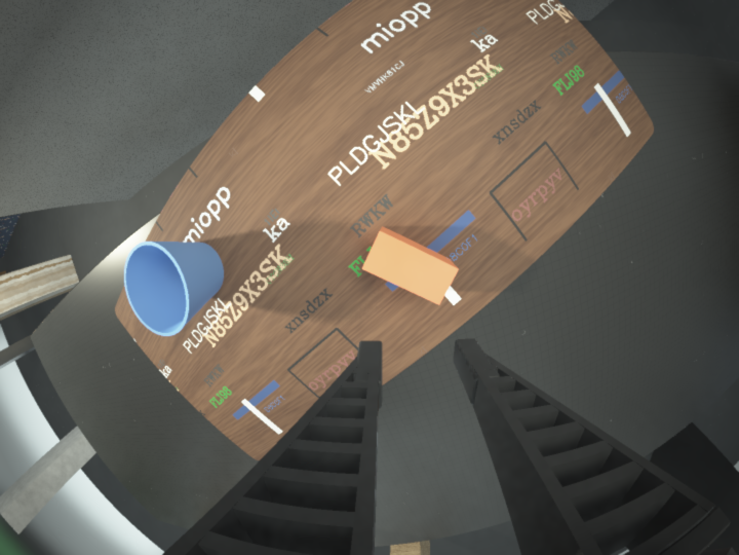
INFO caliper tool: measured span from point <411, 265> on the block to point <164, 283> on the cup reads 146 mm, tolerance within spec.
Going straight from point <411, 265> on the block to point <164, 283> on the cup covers 146 mm.
